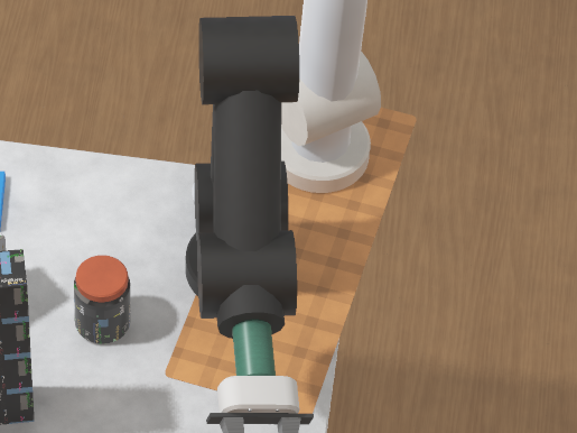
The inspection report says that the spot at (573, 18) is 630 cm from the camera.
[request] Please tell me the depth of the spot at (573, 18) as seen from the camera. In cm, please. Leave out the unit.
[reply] 630
